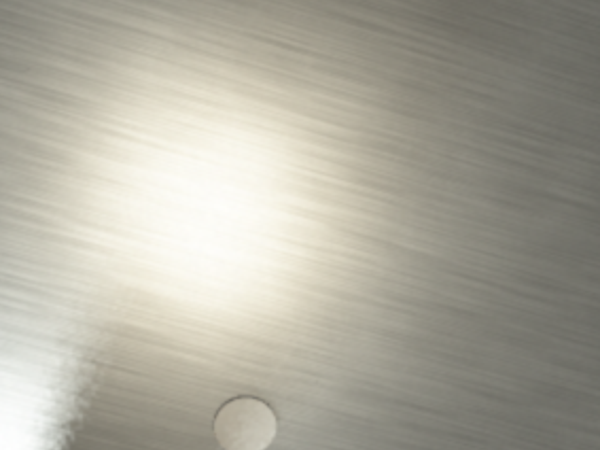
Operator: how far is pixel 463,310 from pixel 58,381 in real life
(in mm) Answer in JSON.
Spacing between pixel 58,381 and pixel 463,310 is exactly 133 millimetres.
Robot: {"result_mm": 133}
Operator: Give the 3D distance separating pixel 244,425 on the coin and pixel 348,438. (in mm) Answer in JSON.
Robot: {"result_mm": 36}
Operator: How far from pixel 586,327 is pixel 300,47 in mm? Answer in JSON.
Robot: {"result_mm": 131}
